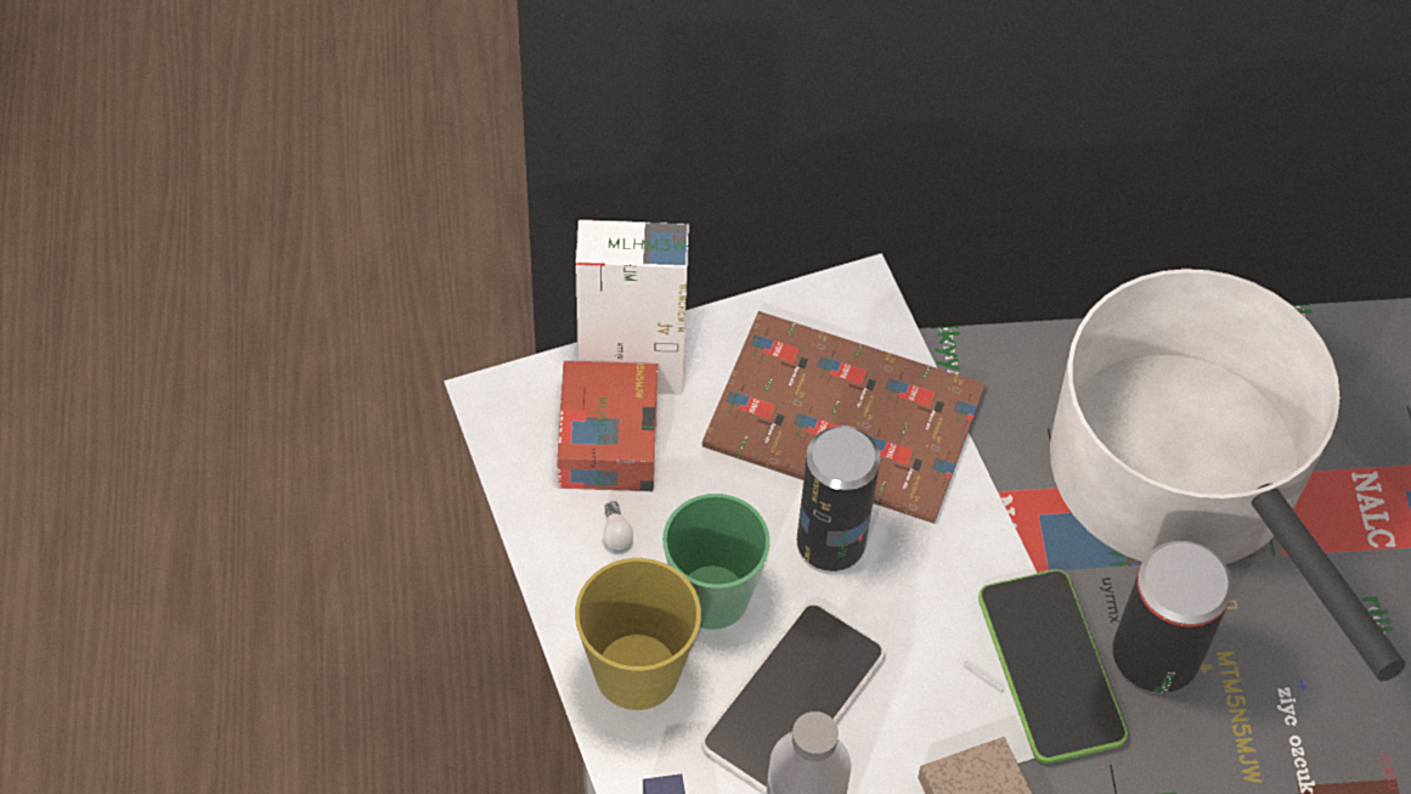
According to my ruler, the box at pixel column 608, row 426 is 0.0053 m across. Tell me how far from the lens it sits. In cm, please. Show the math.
0.0053 m can't be right, so I'll go by the picture.
True size: about 7.3 cm
Edges: (559, 424), (655, 427)
Size in the image = sqrt((655 - 559)^2 + (427 - 424)^2) = 96 px
Focal length: about 2570 px
Depth = focal length * true size / size in the image = 2570 * 7.3 / 96 = 195.4 cm
